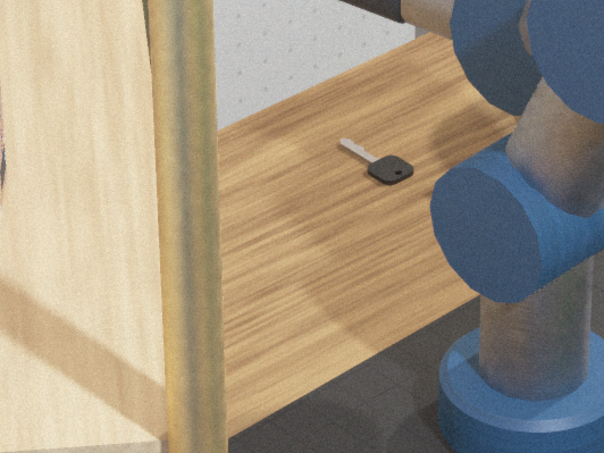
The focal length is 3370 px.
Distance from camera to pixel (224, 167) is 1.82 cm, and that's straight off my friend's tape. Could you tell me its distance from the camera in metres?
That 1.82 cm doesn't fit this picture. I'd estimate 1.82 m.
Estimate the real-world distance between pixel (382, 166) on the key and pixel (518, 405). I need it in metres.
They're about 0.26 m apart.
